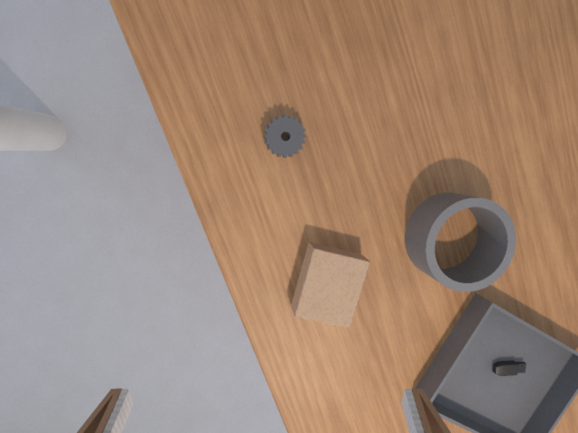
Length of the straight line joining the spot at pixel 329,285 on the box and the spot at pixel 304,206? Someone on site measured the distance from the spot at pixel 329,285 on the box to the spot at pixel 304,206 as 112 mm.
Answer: 112 mm
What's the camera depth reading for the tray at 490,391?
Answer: 620 mm
